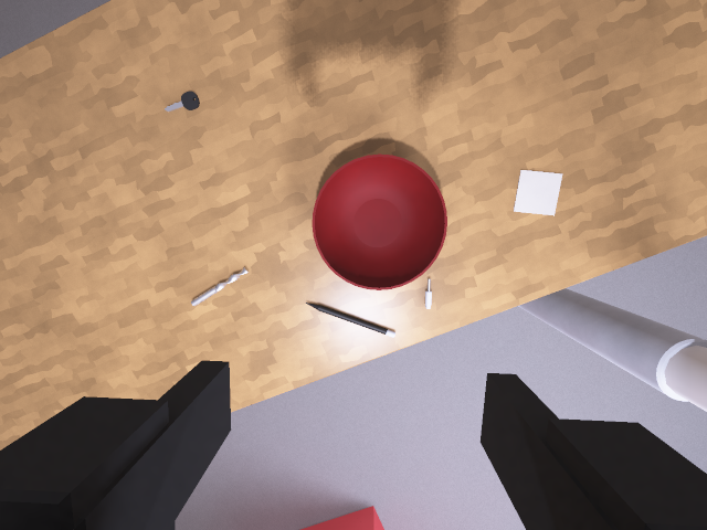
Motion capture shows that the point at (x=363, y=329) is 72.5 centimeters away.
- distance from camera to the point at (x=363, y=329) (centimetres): 72.5
